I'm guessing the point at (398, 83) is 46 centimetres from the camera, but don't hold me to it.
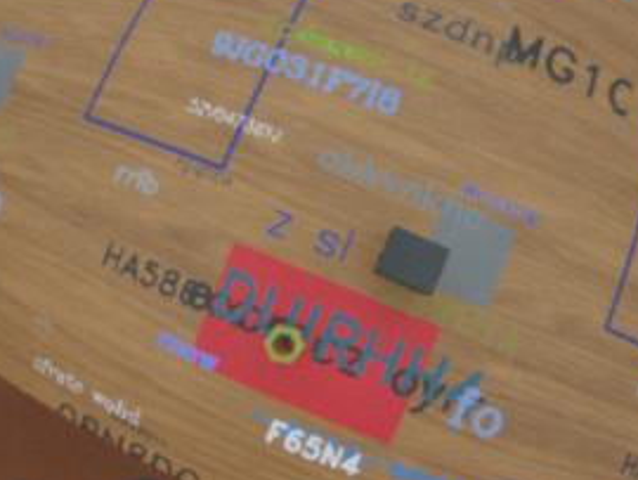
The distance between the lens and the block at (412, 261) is 25 centimetres.
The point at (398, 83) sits 29 centimetres from the camera.
